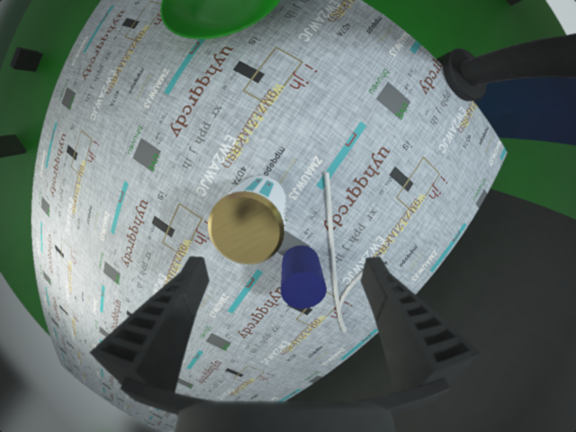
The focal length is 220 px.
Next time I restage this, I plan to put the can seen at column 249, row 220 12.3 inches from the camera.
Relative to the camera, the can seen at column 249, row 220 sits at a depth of 7 inches.
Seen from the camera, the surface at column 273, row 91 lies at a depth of 10 inches.
